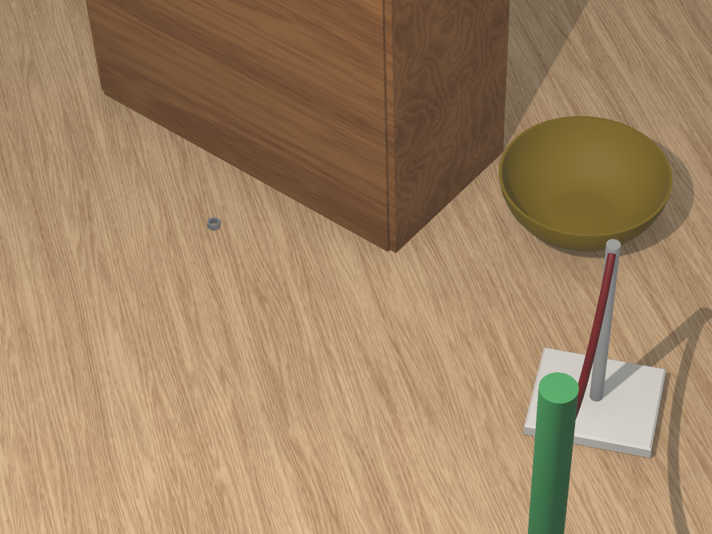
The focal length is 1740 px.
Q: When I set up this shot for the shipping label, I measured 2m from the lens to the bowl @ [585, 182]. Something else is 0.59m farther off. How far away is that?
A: 2.59m.
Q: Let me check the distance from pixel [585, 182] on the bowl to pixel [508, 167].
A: 0.1m.
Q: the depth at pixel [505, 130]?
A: 2.07m.
